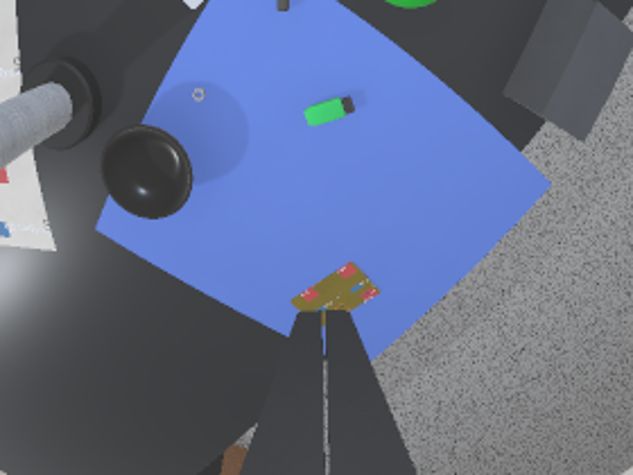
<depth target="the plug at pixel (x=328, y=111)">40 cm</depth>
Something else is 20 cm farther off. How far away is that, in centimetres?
60
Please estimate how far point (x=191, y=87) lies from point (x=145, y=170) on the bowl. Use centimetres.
11.1
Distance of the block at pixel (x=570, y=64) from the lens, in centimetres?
28.9
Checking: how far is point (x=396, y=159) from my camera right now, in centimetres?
43.5
